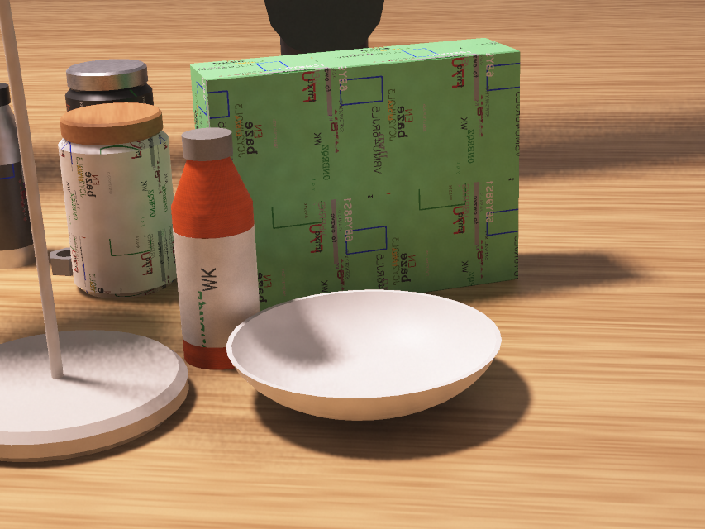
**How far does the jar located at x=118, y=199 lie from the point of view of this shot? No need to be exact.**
86 centimeters

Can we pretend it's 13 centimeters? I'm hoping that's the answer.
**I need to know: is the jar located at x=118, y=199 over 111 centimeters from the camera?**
nope

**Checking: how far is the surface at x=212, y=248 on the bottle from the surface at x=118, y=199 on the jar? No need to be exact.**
15 centimeters

